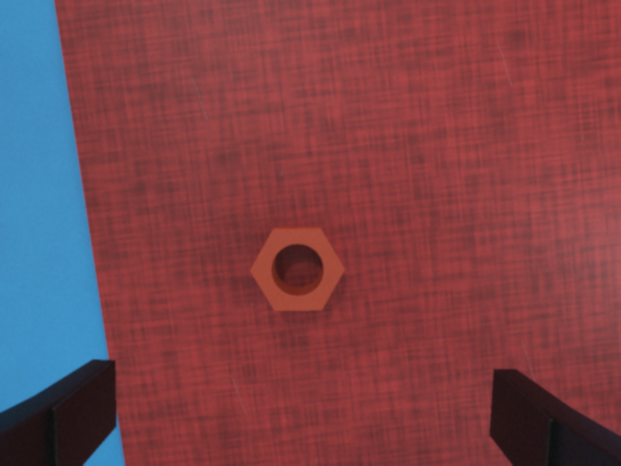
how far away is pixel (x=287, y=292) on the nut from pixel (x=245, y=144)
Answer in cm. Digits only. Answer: 7.8
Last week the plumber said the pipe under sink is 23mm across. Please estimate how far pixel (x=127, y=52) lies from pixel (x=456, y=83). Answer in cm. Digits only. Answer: 16.6
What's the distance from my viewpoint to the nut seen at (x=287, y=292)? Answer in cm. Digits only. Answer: 18.7
